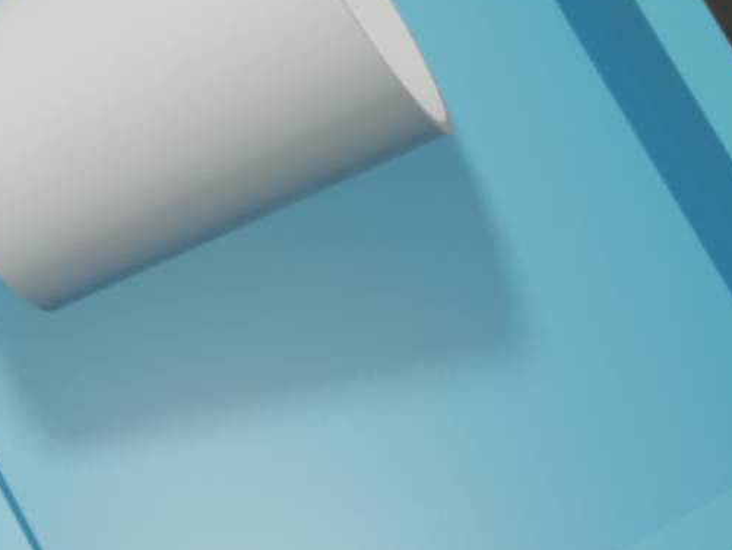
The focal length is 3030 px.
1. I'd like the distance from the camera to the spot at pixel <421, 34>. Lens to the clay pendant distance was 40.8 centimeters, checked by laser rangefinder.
74.9 centimeters.
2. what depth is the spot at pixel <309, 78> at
64.6 centimeters.
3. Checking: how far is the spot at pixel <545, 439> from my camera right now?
72.3 centimeters.
